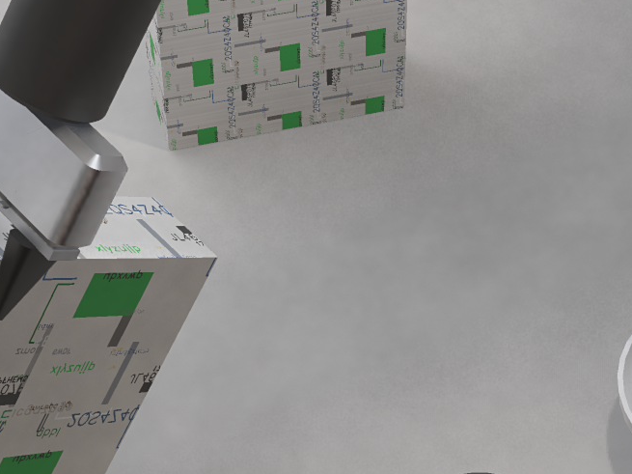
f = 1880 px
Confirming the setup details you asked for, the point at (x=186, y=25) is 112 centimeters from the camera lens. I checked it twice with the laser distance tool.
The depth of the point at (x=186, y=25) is 112 centimeters.
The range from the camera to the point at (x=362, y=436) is 102 centimeters.
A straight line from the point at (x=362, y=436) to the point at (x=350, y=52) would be 26.8 centimeters long.
